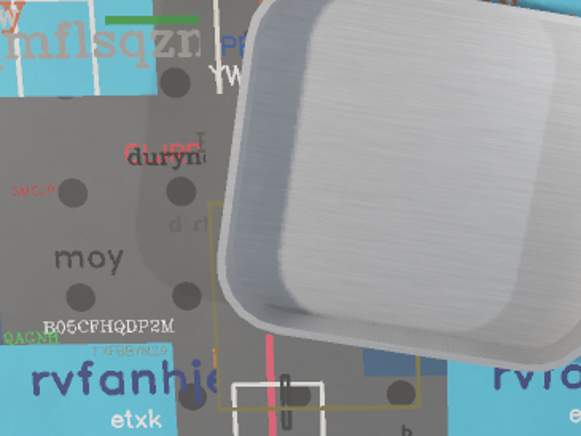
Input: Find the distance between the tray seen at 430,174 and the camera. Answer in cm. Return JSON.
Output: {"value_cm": 41.8}
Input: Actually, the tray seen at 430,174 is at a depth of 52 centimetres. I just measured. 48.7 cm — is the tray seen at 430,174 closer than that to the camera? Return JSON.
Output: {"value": false}
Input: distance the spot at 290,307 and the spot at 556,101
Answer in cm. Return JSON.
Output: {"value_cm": 16.9}
